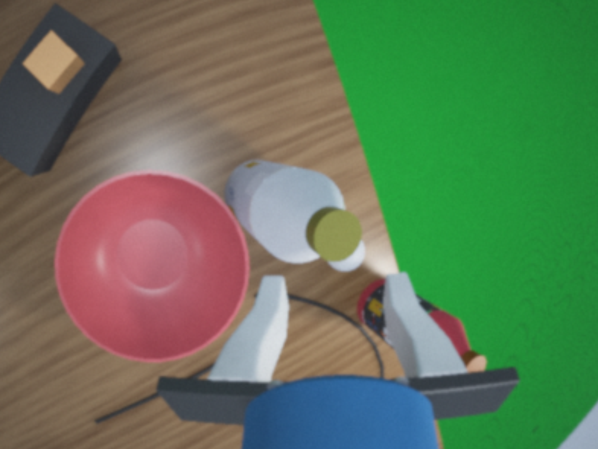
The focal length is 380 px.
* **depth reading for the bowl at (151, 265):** 0.347m
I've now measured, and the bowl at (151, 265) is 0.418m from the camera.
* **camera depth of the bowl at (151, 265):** 0.418m
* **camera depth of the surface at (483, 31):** 1.825m
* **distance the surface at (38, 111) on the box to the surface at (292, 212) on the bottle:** 0.255m
